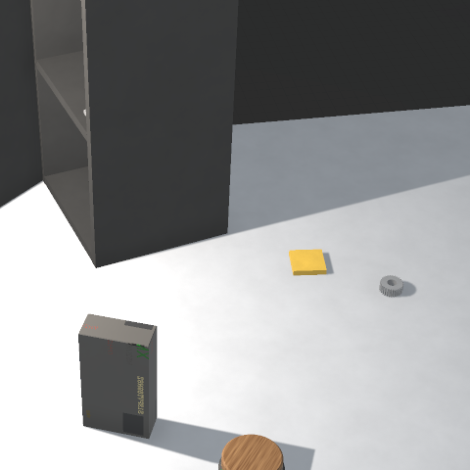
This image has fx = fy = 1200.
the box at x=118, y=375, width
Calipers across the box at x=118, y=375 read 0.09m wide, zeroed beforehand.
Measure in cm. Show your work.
Real size ≈ 9.0 cm (your figure)
No estimate is needed, so the answer is 9.0 cm.
